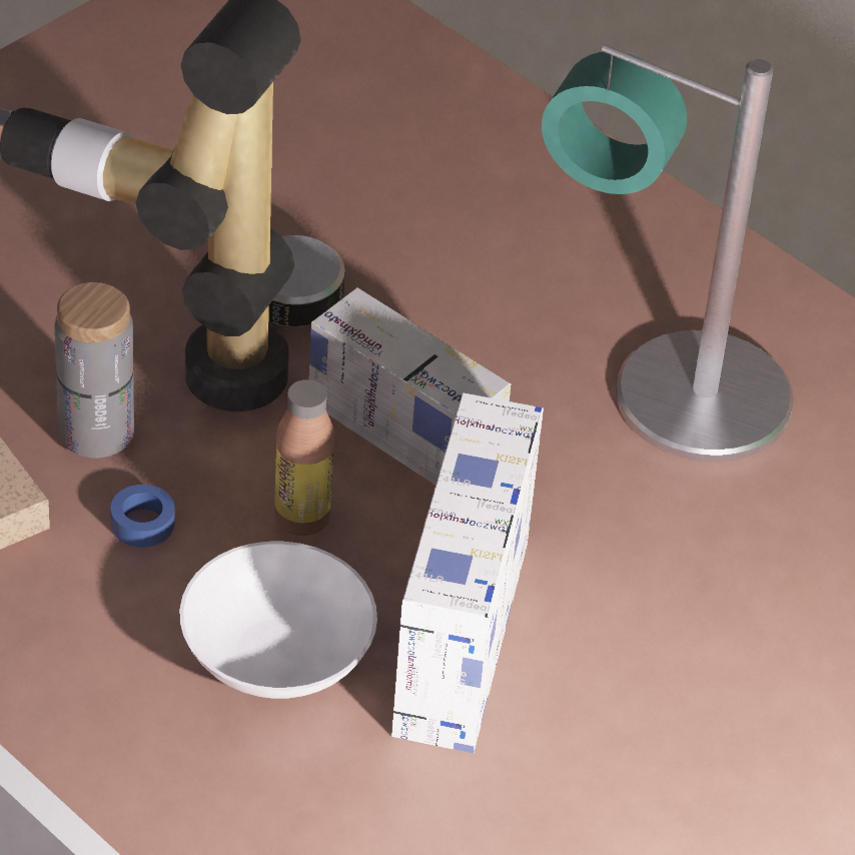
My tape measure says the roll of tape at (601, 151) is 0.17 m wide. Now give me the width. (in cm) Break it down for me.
Real span = 17.0 cm (as stated)
So the width is 17.0 cm.
